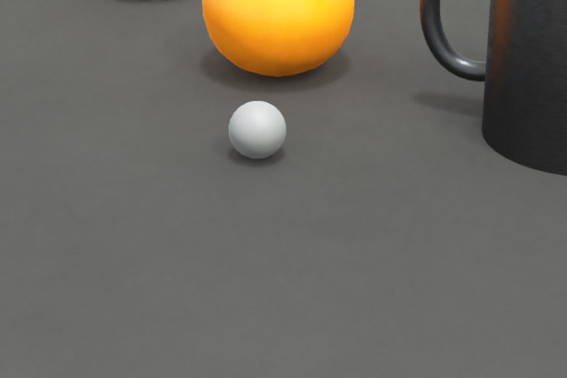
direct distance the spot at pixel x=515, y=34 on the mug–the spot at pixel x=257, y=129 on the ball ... 12.1 centimetres.
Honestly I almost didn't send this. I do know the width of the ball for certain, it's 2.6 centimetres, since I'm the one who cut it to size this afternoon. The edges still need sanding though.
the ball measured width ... 2.6 centimetres.
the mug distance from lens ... 55.2 centimetres.
